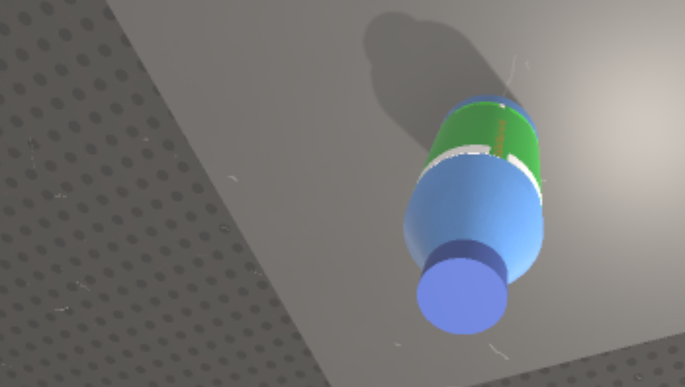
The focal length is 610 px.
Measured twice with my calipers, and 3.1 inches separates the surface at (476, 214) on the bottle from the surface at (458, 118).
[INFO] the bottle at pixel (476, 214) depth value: 7 inches
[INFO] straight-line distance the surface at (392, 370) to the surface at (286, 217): 4.1 inches
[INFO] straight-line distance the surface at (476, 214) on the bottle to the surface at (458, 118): 3.1 inches
